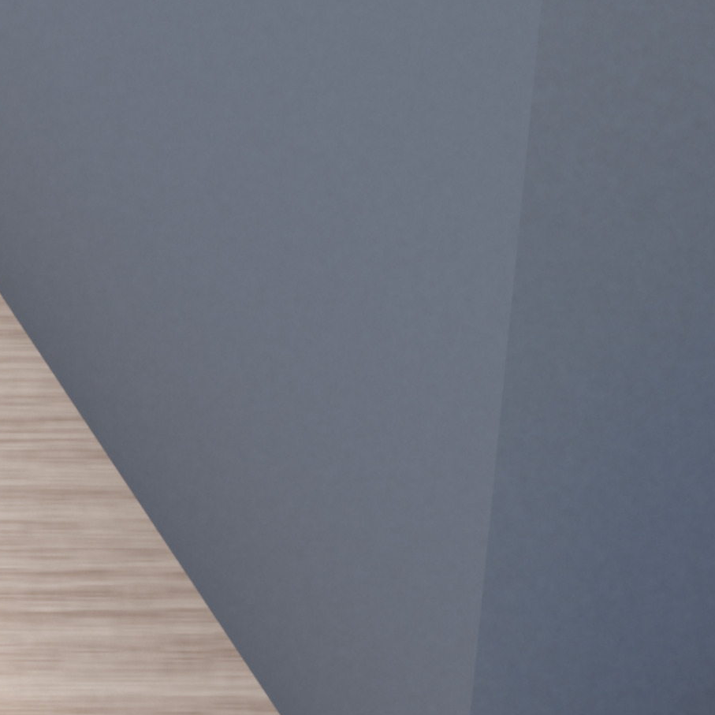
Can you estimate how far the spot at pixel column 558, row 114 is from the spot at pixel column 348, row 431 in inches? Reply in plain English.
A string stretched from the spot at pixel column 348, row 431 to the spot at pixel column 558, row 114 would measure 4.1 in.
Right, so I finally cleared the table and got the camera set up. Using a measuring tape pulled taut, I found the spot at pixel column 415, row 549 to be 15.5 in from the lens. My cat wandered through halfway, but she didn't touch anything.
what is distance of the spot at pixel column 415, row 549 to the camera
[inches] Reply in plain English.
Along the camera's viewing axis, the spot at pixel column 415, row 549 is 15.5 in out.
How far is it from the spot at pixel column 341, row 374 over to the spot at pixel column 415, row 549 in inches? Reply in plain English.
The distance from the spot at pixel column 341, row 374 to the spot at pixel column 415, row 549 is 1.3 in.
